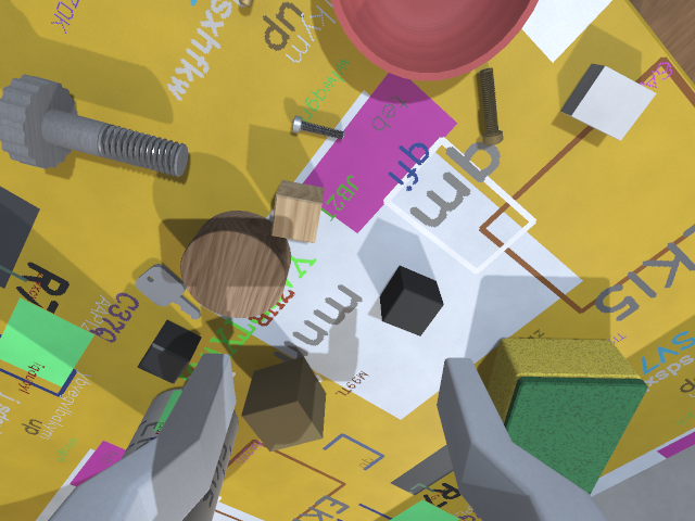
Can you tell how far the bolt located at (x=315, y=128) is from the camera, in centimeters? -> Somewhere near 19.5 cm.
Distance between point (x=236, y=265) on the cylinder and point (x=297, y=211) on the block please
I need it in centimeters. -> Straight line: 4.4 cm.
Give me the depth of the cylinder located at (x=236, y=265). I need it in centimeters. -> 21.1 cm from the camera.
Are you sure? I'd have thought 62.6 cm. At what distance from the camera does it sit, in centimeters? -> 21.1 cm from the camera.
